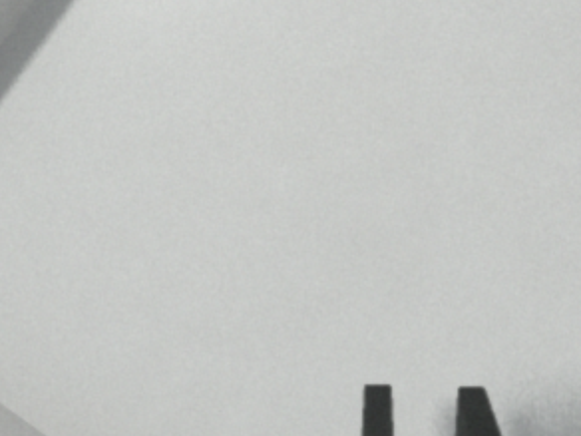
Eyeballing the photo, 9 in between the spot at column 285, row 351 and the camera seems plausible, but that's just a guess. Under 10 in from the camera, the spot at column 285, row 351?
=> Yes.
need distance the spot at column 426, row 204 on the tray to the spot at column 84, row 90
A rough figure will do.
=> About 4 in.
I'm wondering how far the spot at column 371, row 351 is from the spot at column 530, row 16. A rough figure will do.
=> About 4 in.
